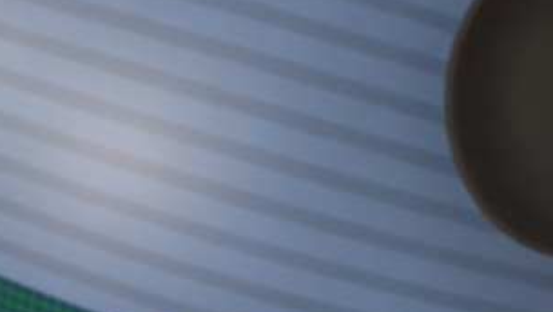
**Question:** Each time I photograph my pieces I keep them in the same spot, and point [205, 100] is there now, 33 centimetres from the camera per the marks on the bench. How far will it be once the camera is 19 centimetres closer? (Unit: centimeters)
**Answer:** 14 centimetres

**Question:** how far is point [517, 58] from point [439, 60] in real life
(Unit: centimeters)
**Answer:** 4.5 centimetres

